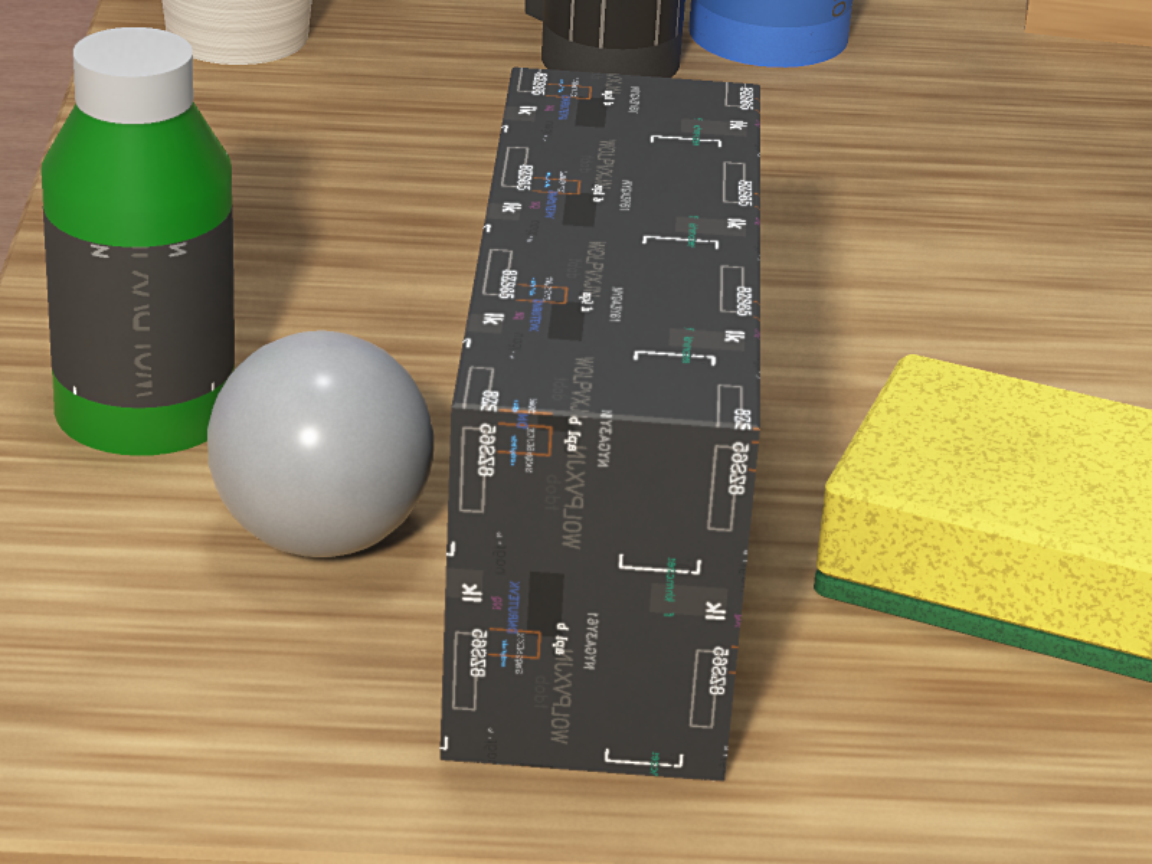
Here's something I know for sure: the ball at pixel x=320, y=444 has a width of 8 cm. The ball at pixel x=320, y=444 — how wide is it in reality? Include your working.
Real span = 8.0 cm, as given
So the width is 8.0 cm.
